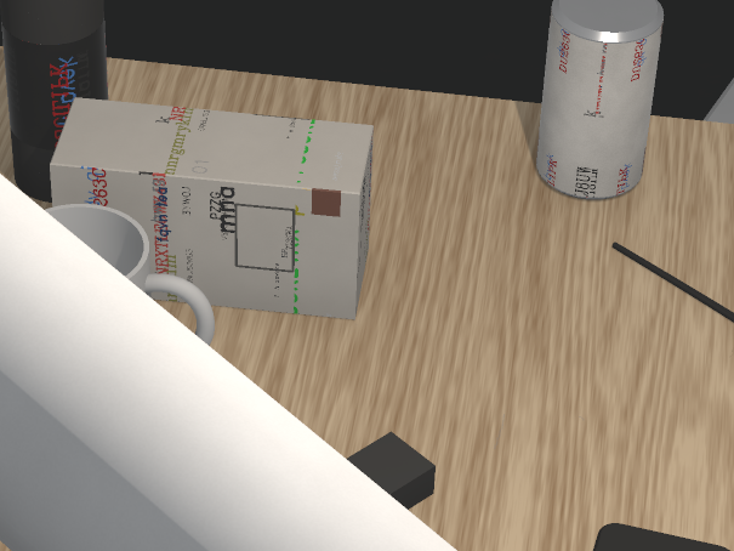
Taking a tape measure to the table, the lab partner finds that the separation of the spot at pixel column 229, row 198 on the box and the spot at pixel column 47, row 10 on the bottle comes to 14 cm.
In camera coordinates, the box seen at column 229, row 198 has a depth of 118.7 cm.
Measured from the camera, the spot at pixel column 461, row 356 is 121 cm away.
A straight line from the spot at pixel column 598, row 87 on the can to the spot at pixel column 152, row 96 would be 27.4 cm long.
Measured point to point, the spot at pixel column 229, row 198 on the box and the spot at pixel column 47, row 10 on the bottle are 14 cm apart.
